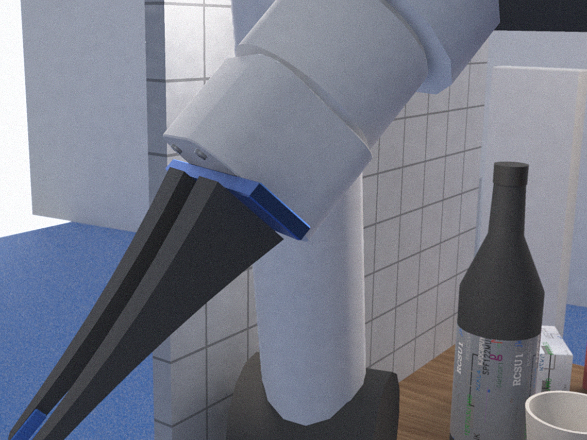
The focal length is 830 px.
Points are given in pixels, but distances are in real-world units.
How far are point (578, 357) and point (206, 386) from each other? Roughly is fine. 3.01m
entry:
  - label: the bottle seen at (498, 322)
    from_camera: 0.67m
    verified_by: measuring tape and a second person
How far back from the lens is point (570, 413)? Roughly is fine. The camera is 0.68m from point (570, 413).
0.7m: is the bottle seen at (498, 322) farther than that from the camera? No
